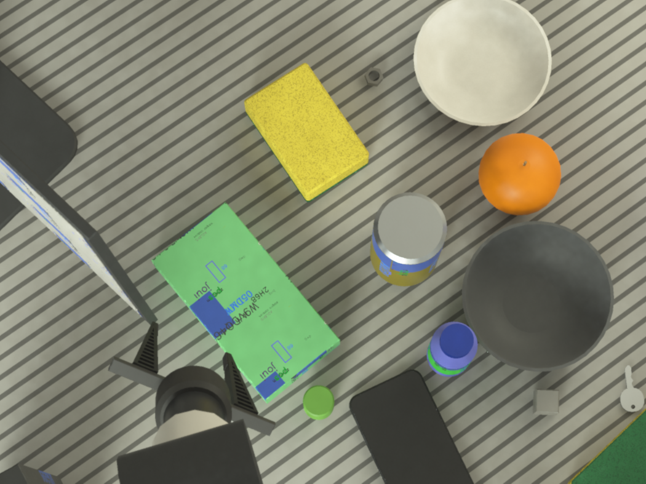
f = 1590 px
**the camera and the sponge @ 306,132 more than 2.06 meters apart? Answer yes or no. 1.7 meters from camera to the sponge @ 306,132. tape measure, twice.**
No.

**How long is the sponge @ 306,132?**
0.13 meters.

